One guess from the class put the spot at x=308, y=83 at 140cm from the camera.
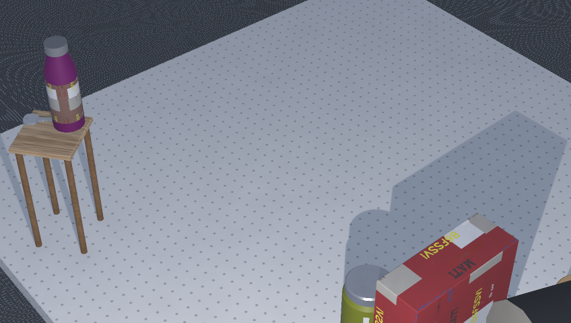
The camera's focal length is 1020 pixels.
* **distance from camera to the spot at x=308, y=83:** 179cm.
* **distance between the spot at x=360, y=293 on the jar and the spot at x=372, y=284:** 2cm.
